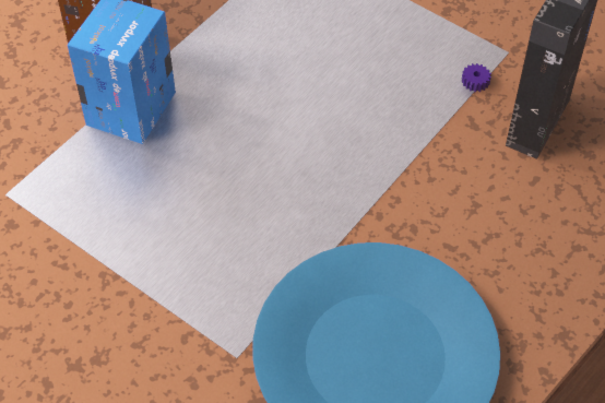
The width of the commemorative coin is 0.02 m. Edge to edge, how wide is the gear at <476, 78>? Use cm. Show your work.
Depth: about 120.4 cm
Edges: (462, 78), (490, 78)
Span in the image = 490 - 462 = 28 px
Focal length: about 1150 px
True span = depth * span in the image / focal length = 120.4 * 28 / 1150 = 2.9 cm
